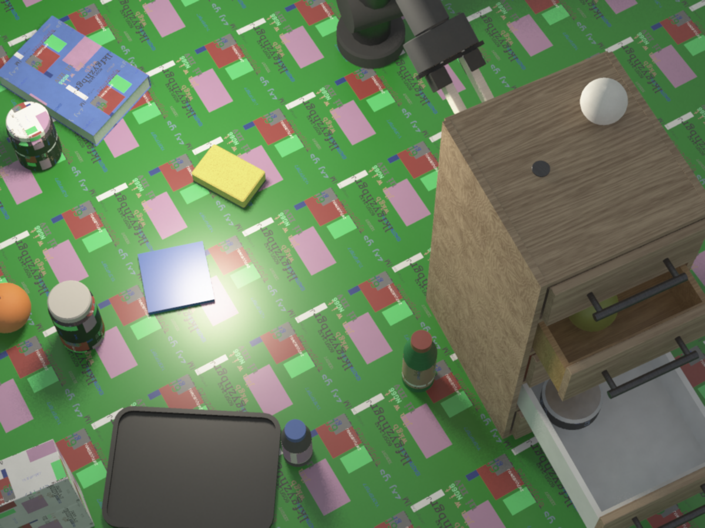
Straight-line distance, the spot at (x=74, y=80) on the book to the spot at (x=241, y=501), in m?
Around 0.76 m.
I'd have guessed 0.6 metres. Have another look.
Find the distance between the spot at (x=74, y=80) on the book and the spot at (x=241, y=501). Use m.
Around 0.76 m.
